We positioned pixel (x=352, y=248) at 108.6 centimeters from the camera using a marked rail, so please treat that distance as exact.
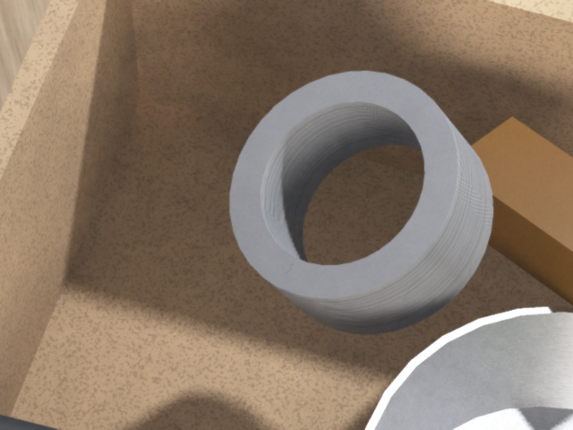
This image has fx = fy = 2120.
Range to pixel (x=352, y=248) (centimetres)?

108.6 centimeters.

